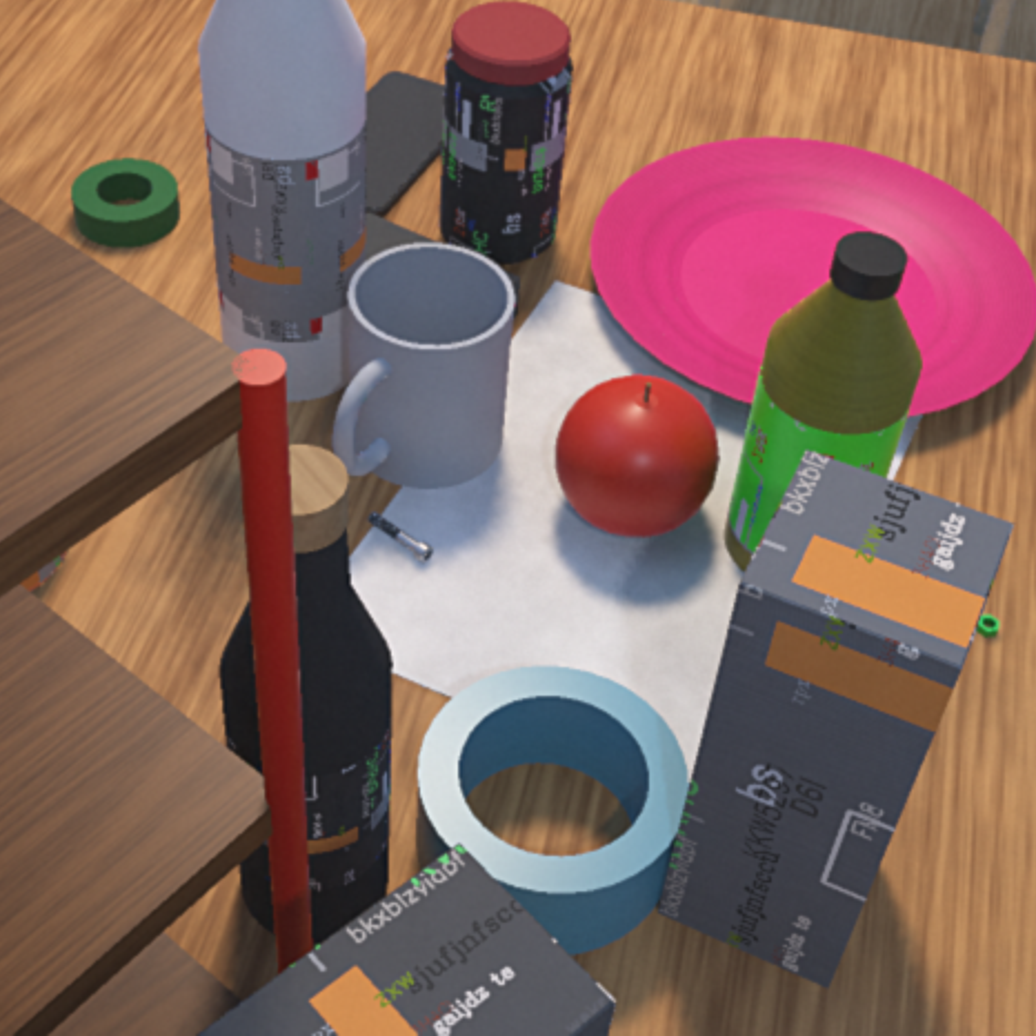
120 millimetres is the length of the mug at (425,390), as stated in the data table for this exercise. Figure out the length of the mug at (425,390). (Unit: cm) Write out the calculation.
Real span: about 12.0 cm (your figure)
No estimate is needed, so the answer is 12.0 cm.
